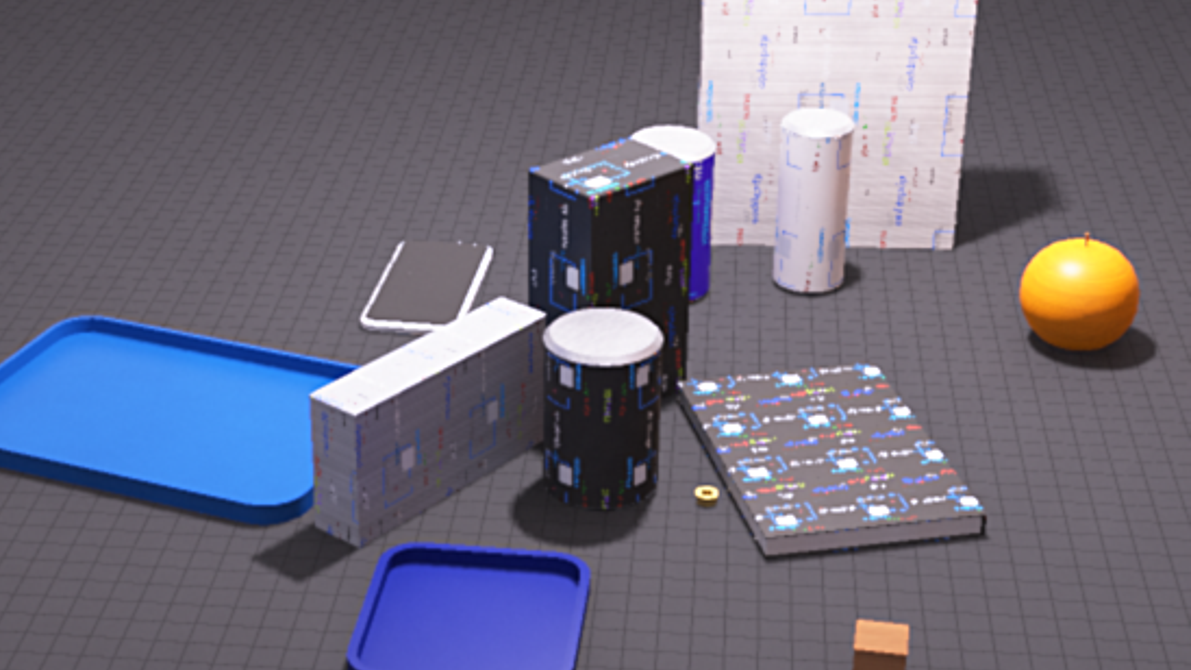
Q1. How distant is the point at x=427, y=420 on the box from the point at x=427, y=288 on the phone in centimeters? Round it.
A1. 31 centimeters

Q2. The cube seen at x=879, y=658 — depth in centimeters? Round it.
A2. About 118 centimeters.

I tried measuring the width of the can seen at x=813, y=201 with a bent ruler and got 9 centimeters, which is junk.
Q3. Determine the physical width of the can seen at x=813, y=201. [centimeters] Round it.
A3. I'd put it at 5 centimeters.

